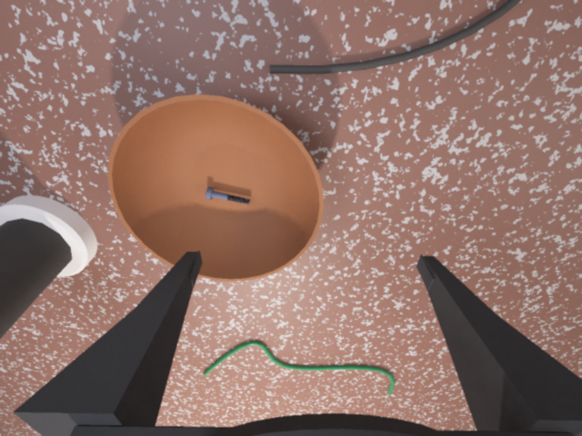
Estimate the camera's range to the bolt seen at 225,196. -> About 0.261 metres.
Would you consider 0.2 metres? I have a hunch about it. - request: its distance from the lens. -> About 0.261 metres.
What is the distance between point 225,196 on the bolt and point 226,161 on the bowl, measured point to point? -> About 0.031 metres.
